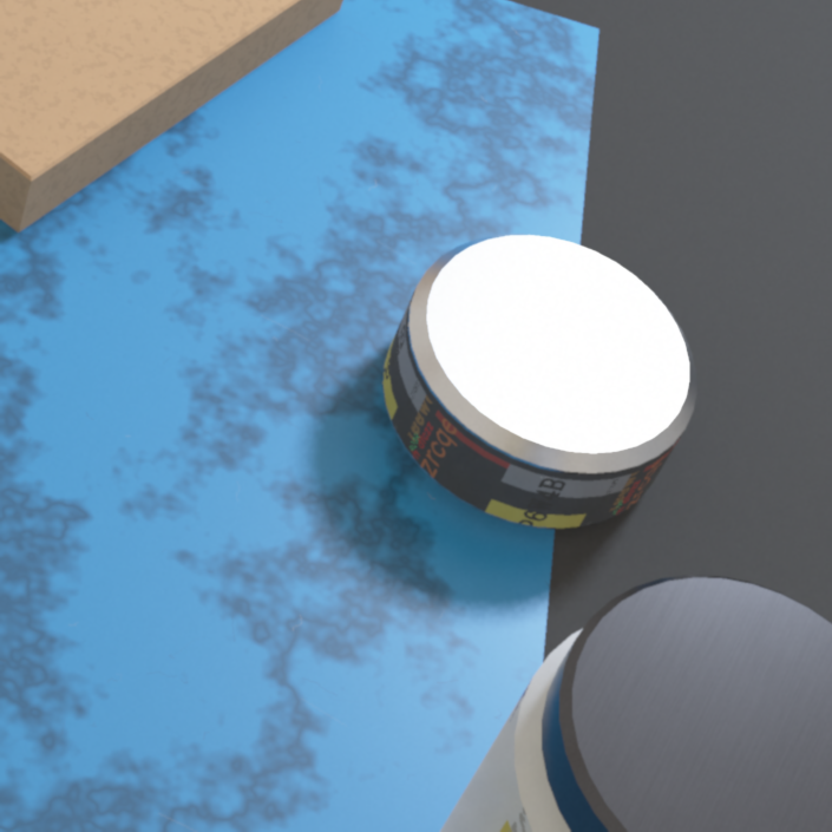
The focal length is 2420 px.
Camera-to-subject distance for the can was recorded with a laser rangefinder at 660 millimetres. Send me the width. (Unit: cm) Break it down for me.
Depth = 66.0 cm (your figure)
Opposite edges: (404, 315), (672, 449)
Apparent size = √((672 - 404)² + (449 - 315)²) = 300 px
True size = depth × apparent size / focal length = 66.0 × 300 / 2420 = 8.2 cm
